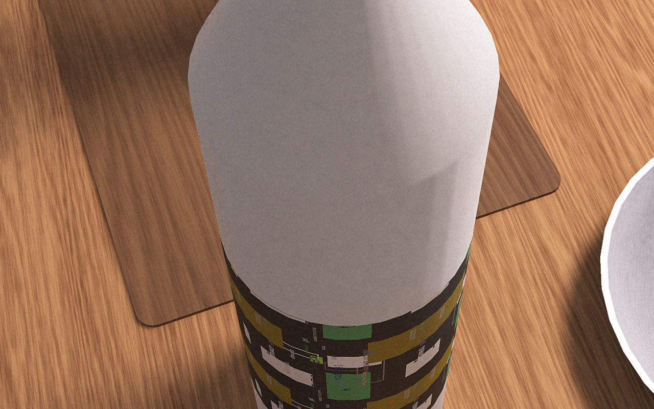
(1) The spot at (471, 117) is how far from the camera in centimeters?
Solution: 28.6 centimetres.
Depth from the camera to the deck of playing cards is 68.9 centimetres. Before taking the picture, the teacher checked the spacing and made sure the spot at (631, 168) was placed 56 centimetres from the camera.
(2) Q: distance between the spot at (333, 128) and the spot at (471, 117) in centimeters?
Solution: 4 centimetres.
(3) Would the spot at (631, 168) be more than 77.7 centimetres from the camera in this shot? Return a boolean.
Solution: False
